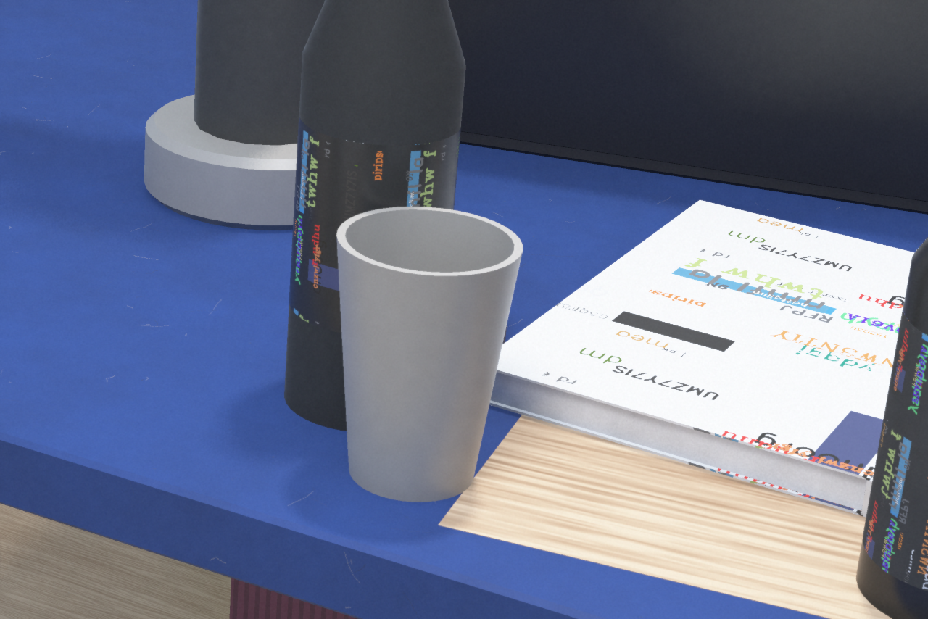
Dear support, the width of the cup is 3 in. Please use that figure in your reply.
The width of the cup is 3 in.
